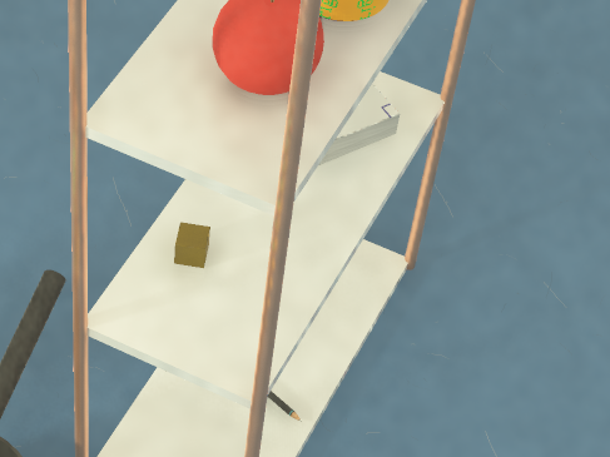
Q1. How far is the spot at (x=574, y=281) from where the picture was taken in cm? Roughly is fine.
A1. 178

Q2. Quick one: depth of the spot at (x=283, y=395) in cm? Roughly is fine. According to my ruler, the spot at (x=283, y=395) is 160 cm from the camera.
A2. 160

